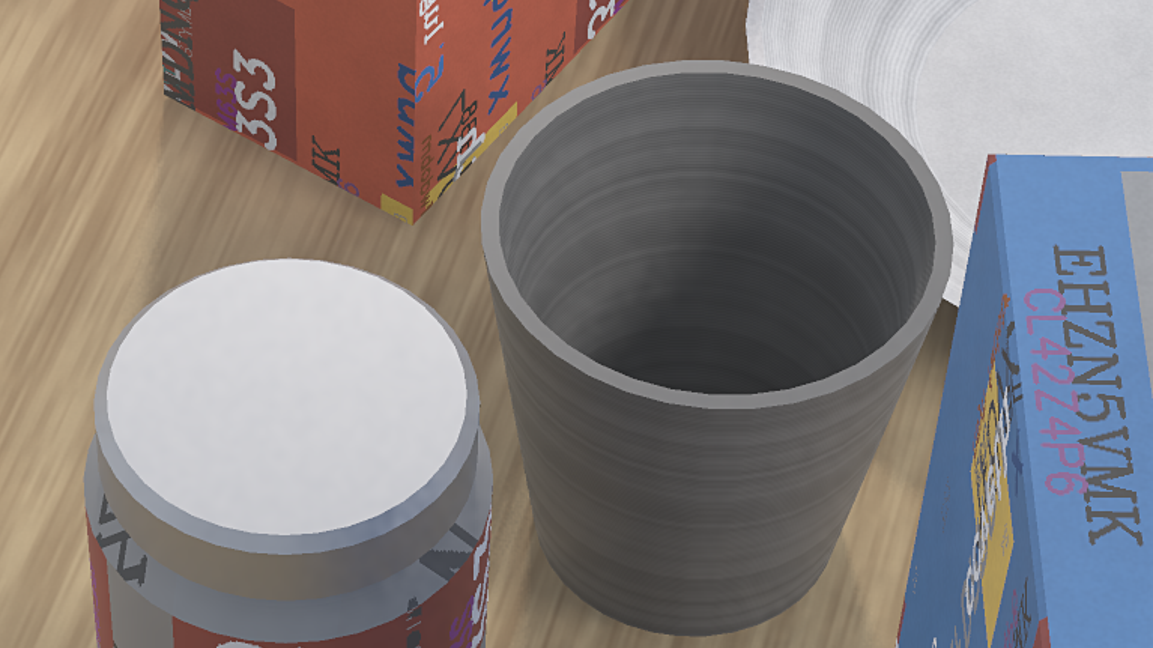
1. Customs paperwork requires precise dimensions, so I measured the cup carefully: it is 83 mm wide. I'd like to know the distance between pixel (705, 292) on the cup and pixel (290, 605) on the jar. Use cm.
17.9 centimeters
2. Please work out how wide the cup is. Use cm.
8.3 centimeters
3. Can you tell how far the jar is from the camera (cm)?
63 centimeters
